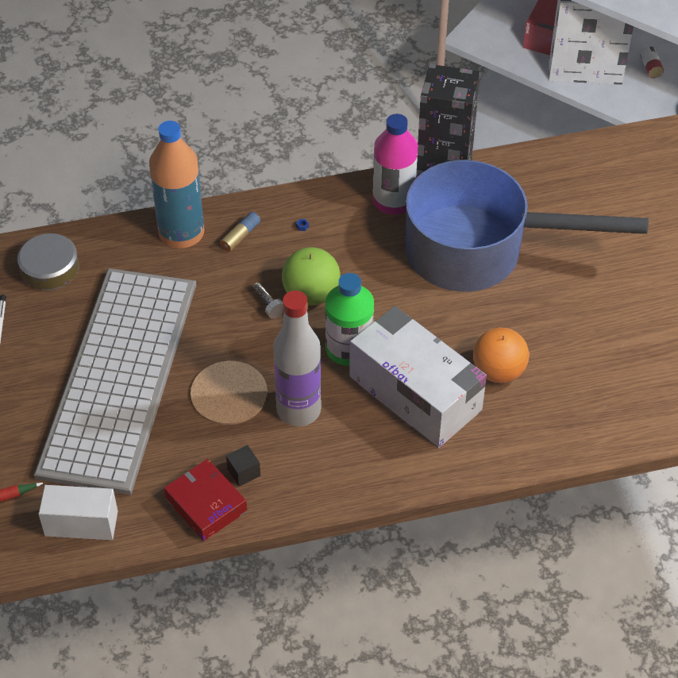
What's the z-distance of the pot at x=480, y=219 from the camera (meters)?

About 2.3 m from the camera.

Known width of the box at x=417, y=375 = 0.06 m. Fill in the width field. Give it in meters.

0.06 m

